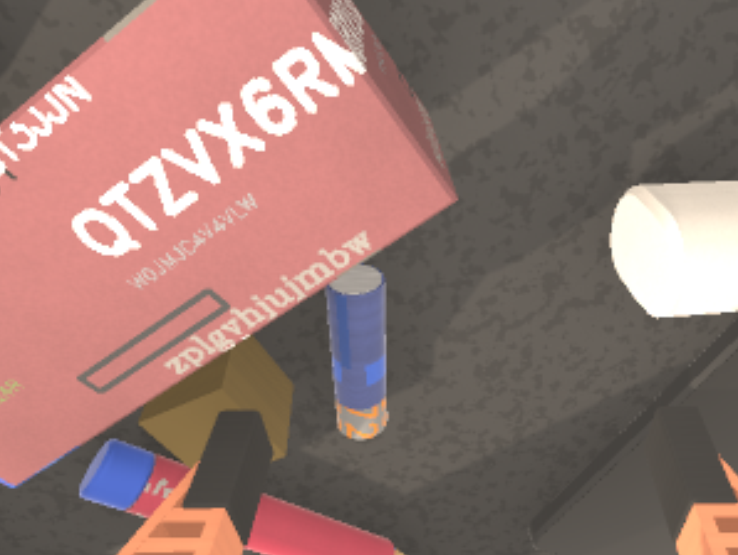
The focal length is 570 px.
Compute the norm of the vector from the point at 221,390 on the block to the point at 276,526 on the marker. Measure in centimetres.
7.3cm or so.
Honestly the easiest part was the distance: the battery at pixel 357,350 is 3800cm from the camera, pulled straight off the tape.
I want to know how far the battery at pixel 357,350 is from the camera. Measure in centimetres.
It looks closer to 14.4cm, so I'd double-check that 3800cm.
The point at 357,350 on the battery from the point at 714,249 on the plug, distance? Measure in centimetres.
About 8.5cm, straight-line.
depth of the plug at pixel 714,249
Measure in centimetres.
10.9cm.
